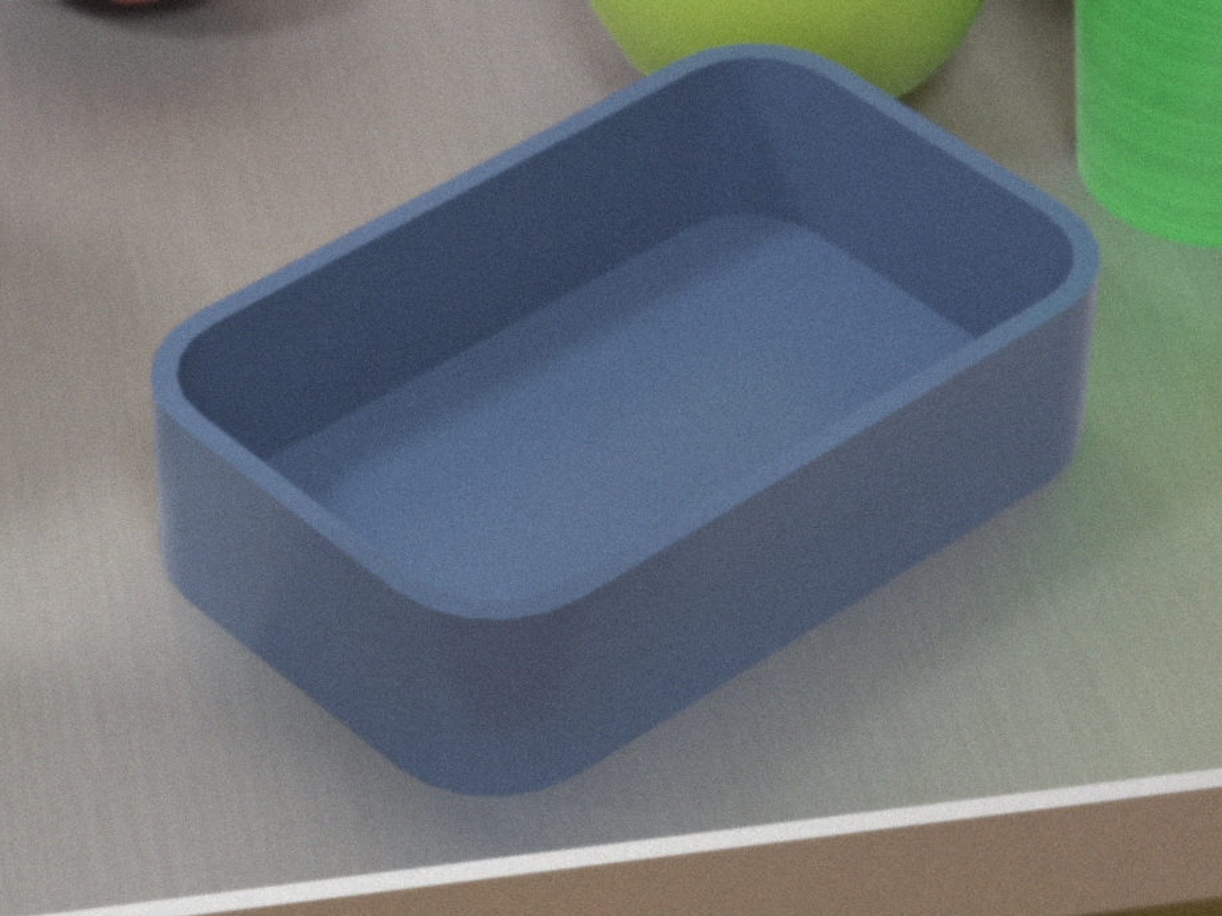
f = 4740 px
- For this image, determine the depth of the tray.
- about 833 millimeters
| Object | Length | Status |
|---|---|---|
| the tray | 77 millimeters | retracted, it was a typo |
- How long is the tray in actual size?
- about 162 millimeters
